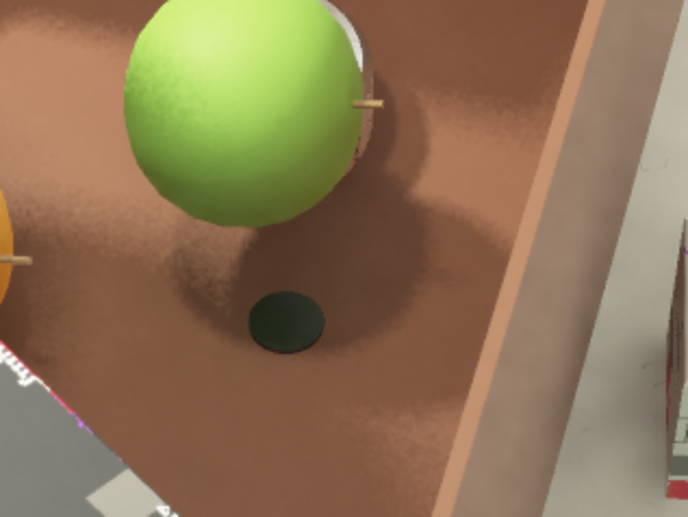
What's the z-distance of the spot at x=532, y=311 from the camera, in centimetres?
78.7 cm
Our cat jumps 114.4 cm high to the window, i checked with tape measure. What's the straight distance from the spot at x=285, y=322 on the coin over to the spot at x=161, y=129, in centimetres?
9.6 cm
